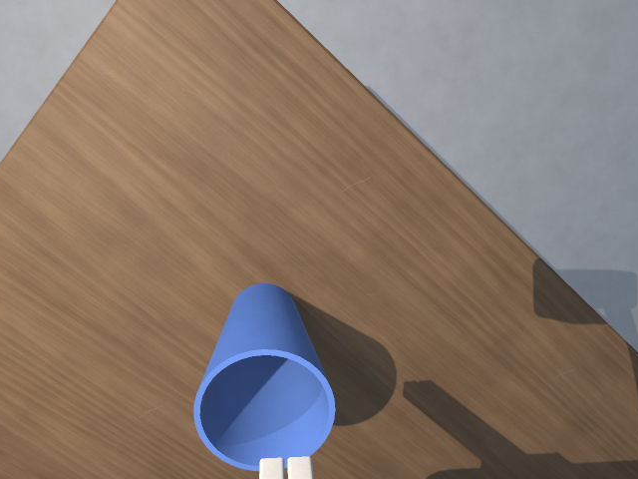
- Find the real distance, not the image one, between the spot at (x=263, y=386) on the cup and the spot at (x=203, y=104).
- 18 cm
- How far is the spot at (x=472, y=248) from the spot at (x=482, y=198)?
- 80.5 cm
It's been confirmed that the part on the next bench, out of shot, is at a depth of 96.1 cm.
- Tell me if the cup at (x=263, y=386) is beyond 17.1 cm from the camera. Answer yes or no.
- yes
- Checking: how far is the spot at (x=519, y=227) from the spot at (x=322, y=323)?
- 91.9 cm
